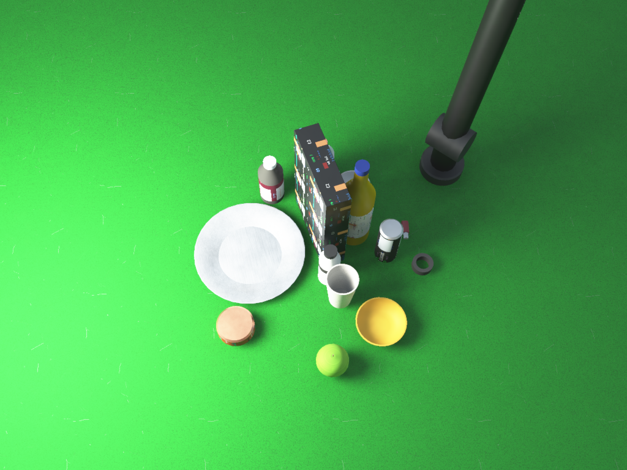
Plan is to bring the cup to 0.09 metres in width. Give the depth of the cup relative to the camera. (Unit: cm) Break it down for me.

True size ~ 7.0 cm
Opposite edges: (327, 286), (357, 286)
Size in the image = 357 - 327 = 30 px
Focal length ~ 690 px
Depth = focal length * true size / size in the image = 690 * 7.0 / 30 = 161.0 cm
